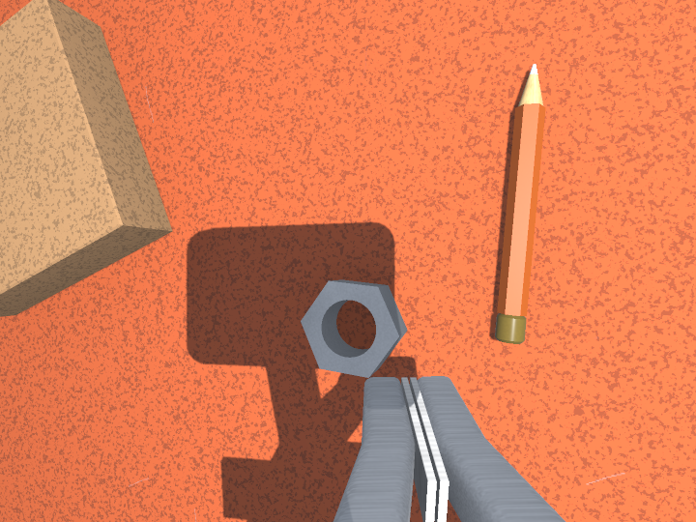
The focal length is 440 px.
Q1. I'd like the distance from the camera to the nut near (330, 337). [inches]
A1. Maybe 6.6 inches.

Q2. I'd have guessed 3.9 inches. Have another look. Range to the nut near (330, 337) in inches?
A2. About 6.6 inches from the camera.

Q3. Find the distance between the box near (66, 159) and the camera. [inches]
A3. I'd say 7.1 inches.

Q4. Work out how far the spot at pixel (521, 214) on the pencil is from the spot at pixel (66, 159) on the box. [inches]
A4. 7 inches or so.

